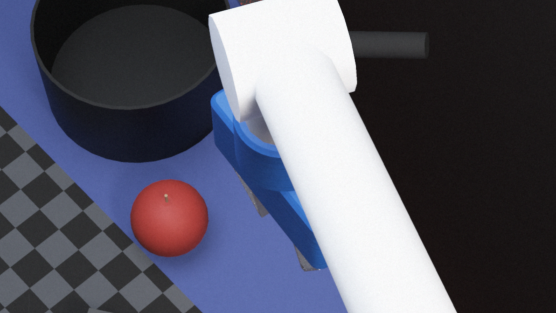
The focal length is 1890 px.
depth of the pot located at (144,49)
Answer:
Roughly 1690 millimeters.
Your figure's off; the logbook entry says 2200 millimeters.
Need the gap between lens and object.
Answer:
From what you told me, 2200 millimeters.
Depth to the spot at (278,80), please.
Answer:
1431 millimeters from the camera.
